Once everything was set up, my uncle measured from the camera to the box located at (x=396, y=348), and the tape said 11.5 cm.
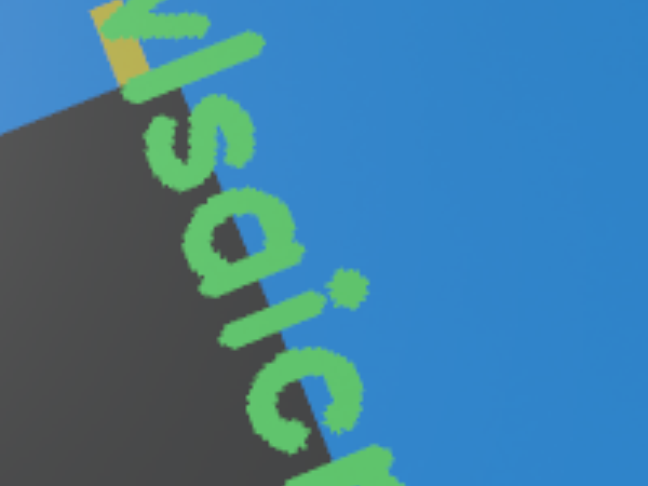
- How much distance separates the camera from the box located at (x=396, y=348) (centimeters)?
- 11.5 cm
